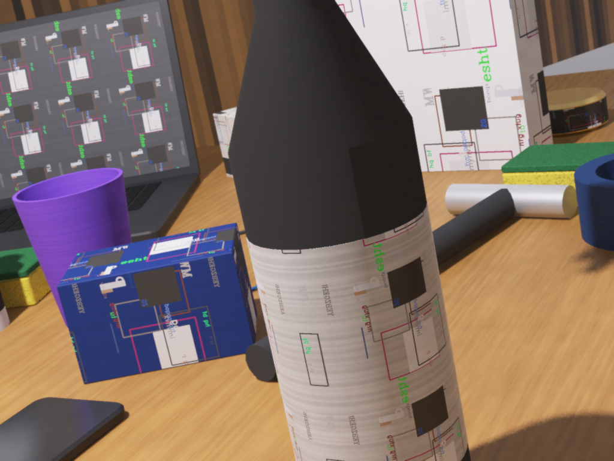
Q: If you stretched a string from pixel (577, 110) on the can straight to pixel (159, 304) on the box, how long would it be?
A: It comes to 57cm.
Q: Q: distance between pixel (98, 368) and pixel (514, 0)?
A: Somewhere around 52.1cm.
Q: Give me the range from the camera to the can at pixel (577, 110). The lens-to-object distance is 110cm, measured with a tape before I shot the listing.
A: 110cm, as you mentioned.
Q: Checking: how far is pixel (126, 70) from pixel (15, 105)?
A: I get 14.2cm.
